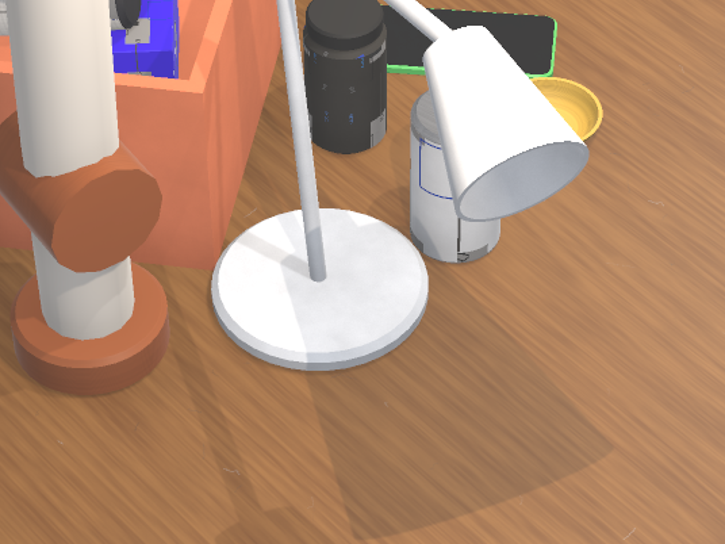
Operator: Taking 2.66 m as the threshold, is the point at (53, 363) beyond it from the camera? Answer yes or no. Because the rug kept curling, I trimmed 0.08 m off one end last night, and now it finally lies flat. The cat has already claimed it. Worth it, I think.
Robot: no
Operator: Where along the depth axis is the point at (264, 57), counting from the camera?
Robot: Somewhere near 1.95 m.
